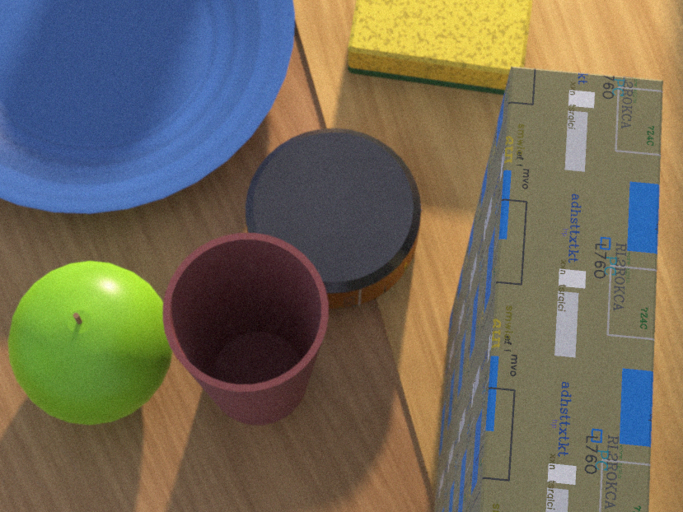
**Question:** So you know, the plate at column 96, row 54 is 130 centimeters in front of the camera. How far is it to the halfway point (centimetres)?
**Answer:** That would be 65 centimeters.

